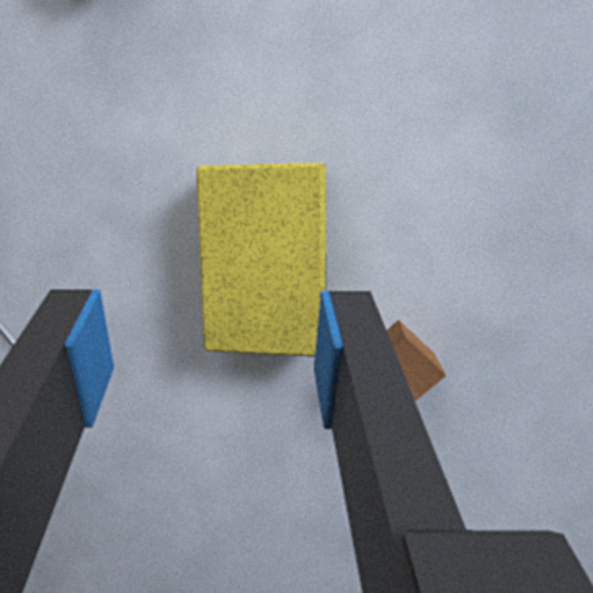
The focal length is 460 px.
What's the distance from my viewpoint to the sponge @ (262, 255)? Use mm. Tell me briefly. 223 millimetres.
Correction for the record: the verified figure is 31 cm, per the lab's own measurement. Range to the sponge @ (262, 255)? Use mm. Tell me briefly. 310 millimetres from the camera.
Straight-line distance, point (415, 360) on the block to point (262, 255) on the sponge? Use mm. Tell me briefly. It comes to 124 millimetres.
